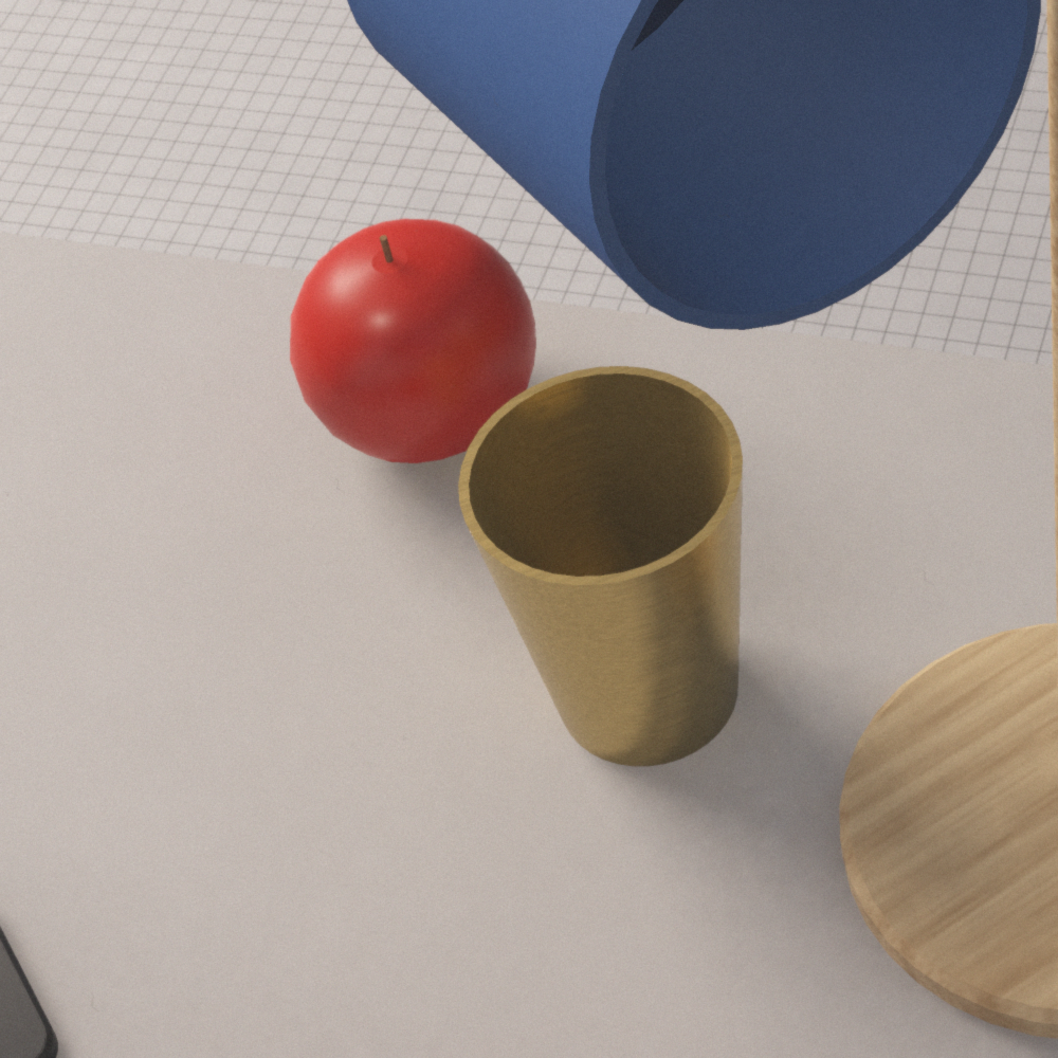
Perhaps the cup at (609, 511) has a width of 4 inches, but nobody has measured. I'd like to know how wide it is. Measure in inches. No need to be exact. 3 inches
